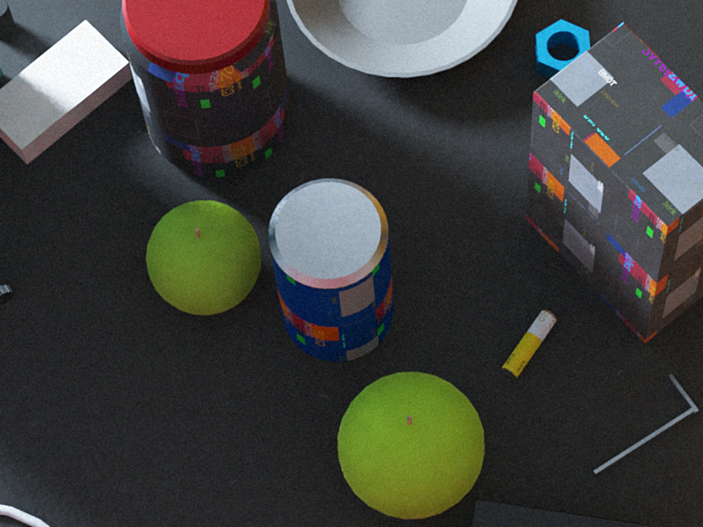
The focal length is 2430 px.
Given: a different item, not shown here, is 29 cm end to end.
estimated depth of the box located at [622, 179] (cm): 128
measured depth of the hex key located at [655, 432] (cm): 140
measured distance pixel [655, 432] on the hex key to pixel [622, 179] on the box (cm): 19
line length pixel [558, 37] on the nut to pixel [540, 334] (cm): 20
